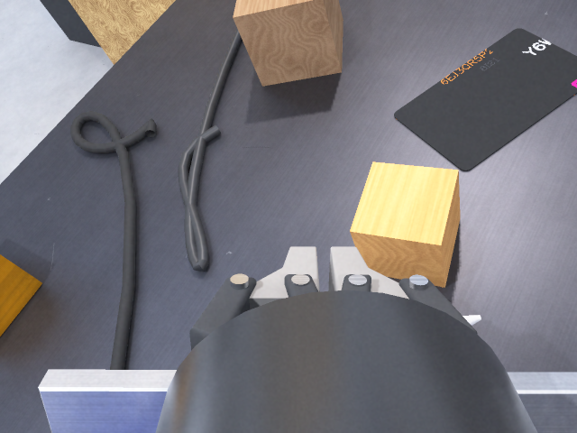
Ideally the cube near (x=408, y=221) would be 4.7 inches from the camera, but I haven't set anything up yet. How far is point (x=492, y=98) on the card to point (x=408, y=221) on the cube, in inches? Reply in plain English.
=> Point (x=492, y=98) on the card and point (x=408, y=221) on the cube are 4.1 inches apart.
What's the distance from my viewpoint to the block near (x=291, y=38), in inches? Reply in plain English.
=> Measured from the camera, the block near (x=291, y=38) is 11.1 inches away.
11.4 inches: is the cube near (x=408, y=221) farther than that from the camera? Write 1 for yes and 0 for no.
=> 0
